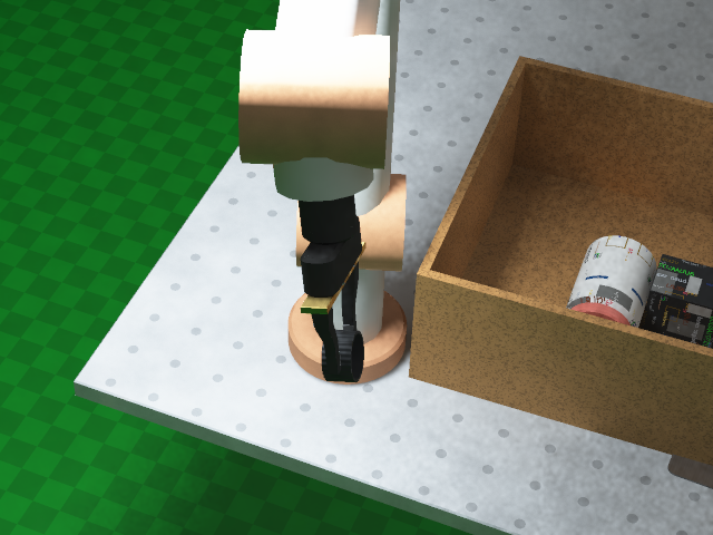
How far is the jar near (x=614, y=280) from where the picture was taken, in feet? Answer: 5.9 ft.
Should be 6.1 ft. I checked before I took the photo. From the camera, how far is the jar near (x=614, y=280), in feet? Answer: 6.1 ft.
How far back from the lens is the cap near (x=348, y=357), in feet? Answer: 4.5 ft.
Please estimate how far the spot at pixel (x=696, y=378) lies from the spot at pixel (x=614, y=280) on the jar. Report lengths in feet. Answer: 0.7 ft.
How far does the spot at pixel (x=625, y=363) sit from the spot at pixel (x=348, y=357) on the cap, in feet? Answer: 1.5 ft.
